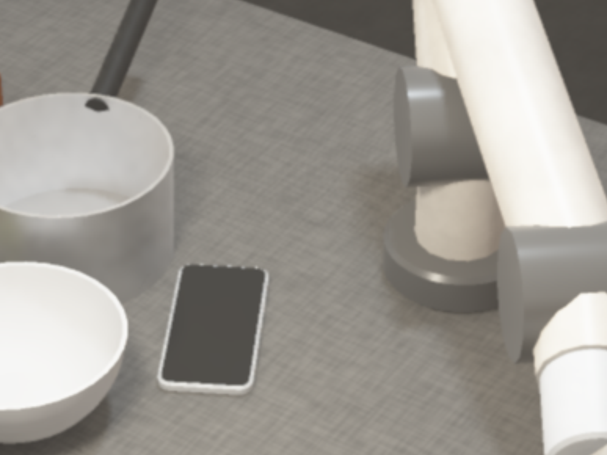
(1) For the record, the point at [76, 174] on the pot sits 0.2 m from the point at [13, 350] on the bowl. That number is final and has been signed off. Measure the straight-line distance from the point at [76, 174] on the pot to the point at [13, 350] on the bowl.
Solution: 0.2 m
